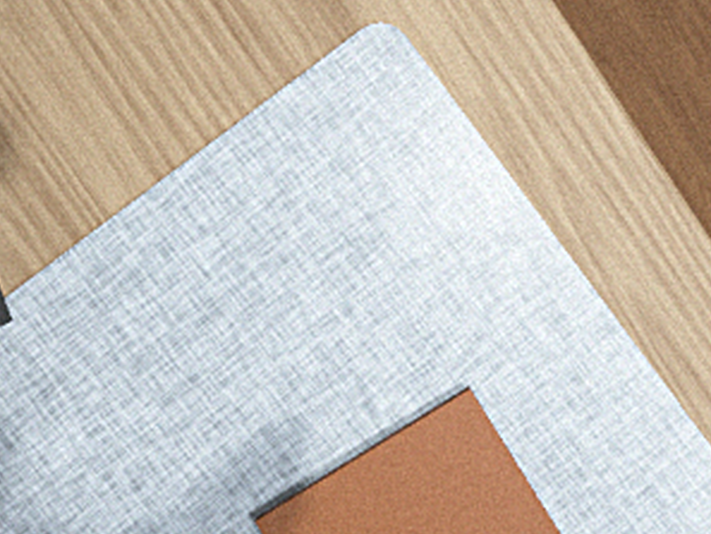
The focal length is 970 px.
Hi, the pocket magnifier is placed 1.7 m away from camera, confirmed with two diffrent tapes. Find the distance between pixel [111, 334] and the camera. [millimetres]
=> 385 millimeters
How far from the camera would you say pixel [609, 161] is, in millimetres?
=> 370 millimeters
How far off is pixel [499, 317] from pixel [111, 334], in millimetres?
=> 151 millimeters
